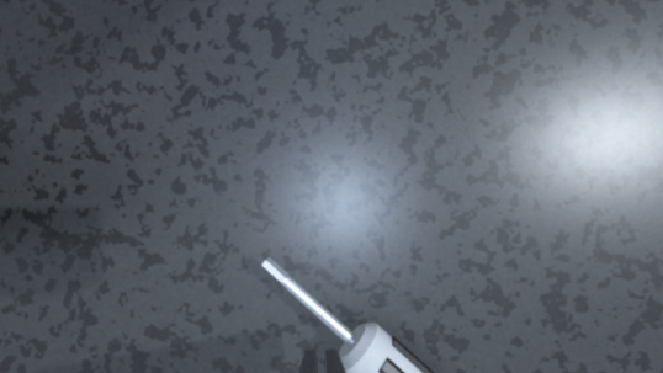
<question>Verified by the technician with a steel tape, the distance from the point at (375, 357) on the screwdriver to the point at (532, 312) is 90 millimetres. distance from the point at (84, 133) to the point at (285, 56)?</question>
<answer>121 millimetres</answer>
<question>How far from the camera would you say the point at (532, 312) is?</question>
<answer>188 millimetres</answer>
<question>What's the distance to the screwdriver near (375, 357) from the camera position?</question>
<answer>162 millimetres</answer>
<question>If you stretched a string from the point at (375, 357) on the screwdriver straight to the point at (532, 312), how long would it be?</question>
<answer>90 millimetres</answer>
